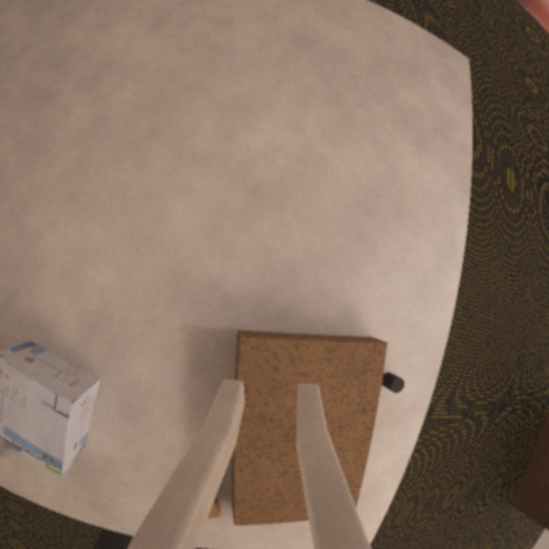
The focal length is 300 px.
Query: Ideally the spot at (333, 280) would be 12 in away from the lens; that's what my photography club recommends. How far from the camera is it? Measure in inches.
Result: 10.5
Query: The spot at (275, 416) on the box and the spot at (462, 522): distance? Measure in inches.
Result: 97.7
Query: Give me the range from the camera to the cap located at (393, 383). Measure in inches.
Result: 10
